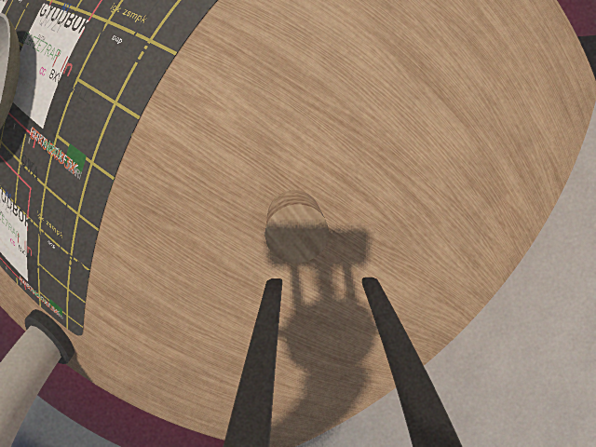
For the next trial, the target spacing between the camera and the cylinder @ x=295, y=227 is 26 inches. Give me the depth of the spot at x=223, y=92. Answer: 6 inches
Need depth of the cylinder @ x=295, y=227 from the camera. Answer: 6 inches
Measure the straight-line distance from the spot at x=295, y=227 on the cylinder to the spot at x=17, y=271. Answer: 15 inches
